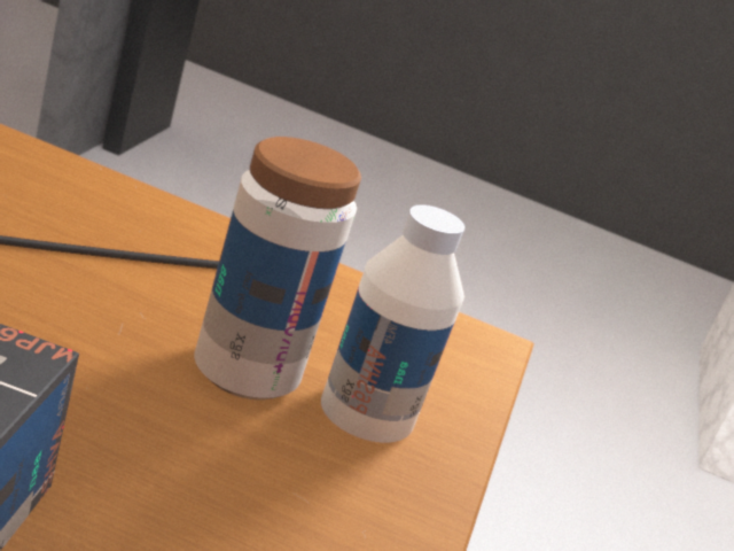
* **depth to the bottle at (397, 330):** 22.7 in
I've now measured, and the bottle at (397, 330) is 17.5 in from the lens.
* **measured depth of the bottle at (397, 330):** 17.5 in
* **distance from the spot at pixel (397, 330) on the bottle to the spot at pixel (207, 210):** 8.2 in
